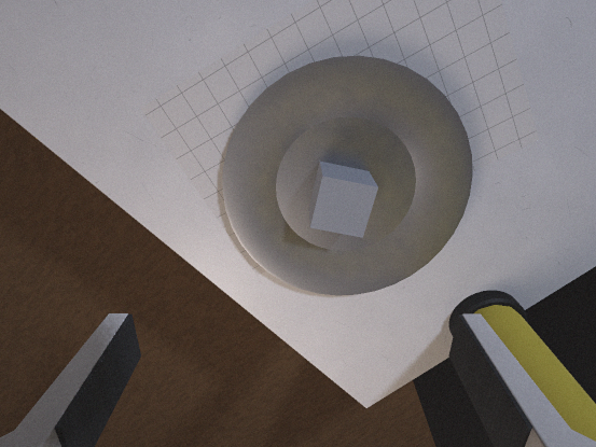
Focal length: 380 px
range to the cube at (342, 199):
35.3 cm
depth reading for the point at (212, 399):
178.4 cm
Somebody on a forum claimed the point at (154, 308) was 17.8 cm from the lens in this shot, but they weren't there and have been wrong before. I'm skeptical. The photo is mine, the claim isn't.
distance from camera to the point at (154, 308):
157.2 cm
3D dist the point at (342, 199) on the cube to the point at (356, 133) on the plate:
7.5 cm
